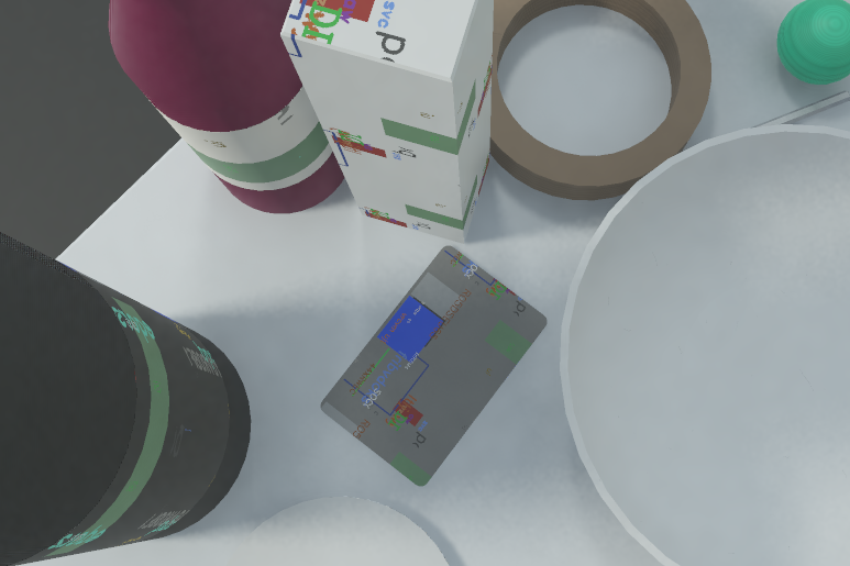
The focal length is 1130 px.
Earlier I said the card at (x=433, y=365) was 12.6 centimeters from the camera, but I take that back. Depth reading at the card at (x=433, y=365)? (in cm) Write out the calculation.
True span ≈ 5.4 cm
Opposite edges: (381, 325), (485, 404)
Span in the image = √((485 − 381)² + (404 − 325)²) = 131 px
Distance from the camera = focal length × true span / span in the image = 1130 × 5.4 / 131 = 46.6 cm
